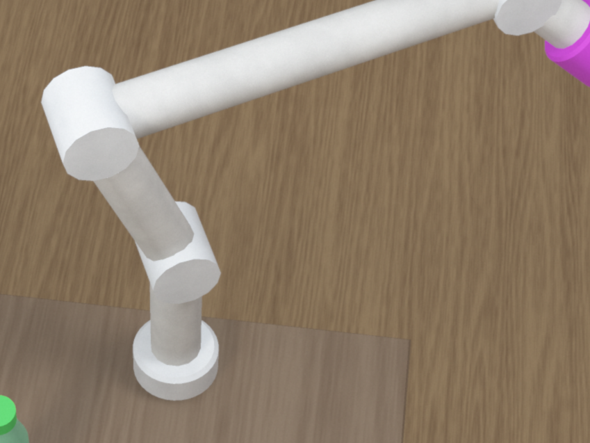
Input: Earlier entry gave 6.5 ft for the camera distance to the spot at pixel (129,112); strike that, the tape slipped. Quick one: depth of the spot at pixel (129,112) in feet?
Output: The camera is 4.7 ft from the spot at pixel (129,112).
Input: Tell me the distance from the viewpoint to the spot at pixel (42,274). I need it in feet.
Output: 9.1 ft or so.
